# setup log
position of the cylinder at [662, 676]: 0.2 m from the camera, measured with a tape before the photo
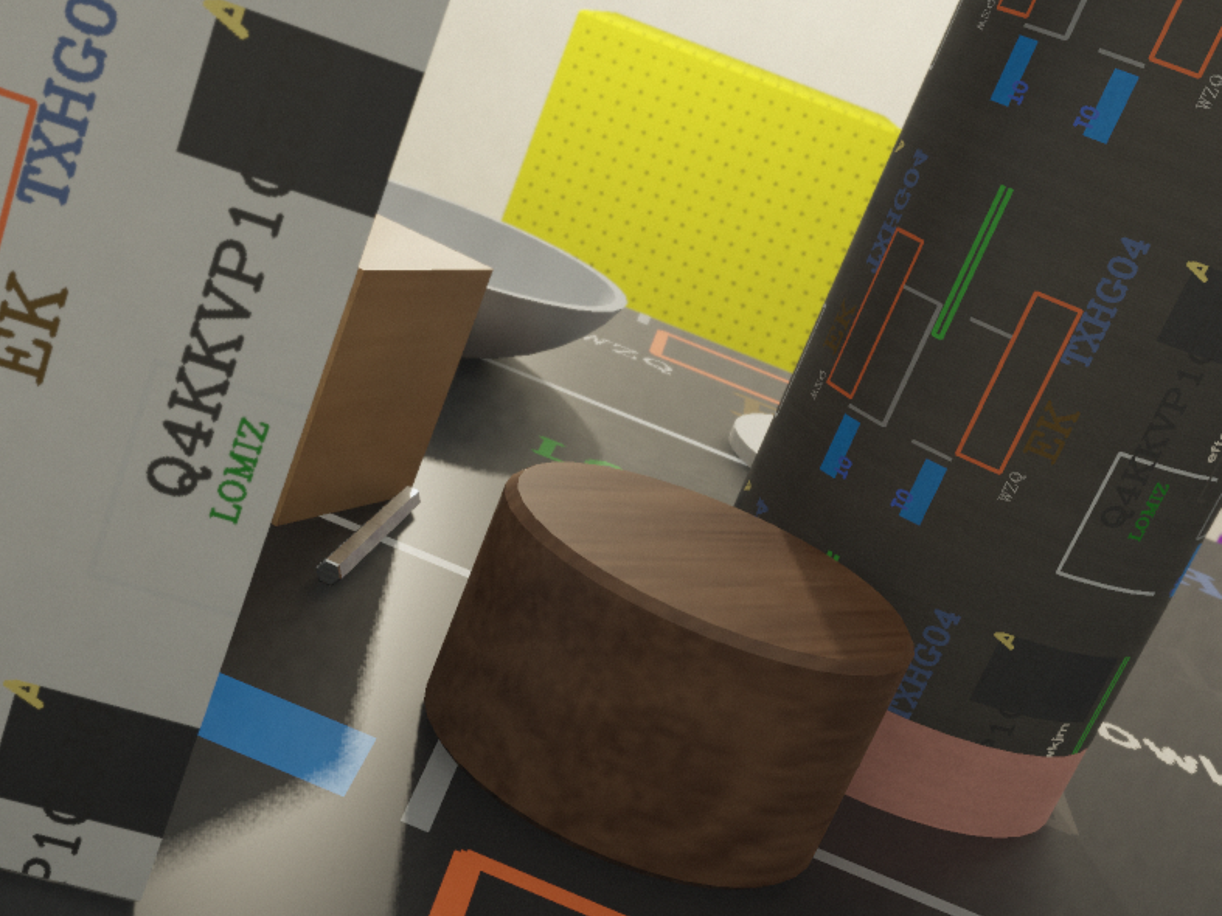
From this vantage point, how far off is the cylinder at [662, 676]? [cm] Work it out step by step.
Distance ≈ 20.0 cm (given)
Answer: 20.0 cm
